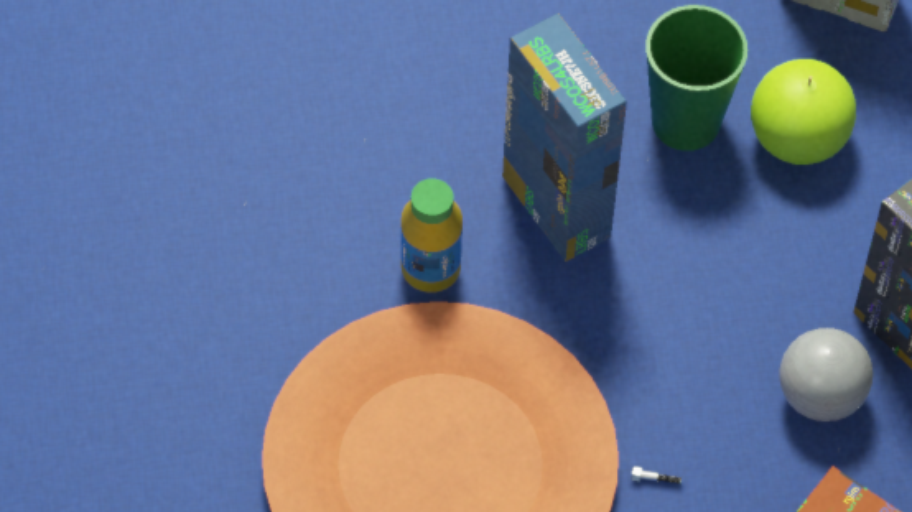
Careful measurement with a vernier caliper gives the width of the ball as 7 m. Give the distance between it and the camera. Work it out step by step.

7 m can't be right, so I'll go by the picture.
Physical span ~ 6.5 cm
Edges: (779, 374), (871, 374)
Span in pixels = 871 - 779 = 92 px
Focal length ~ 3190 px
Distance = focal length * physical span / span in pixels = 3190 * 6.5 / 92 = 225.4 cm
